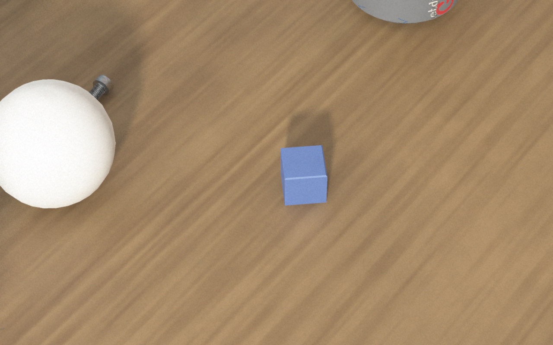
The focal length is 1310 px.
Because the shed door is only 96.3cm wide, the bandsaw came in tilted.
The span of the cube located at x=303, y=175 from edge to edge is 2cm.
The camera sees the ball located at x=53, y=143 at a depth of 54.7cm.
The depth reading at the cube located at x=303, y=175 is 57.4cm.
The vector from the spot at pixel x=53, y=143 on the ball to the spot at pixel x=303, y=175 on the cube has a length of 11cm.
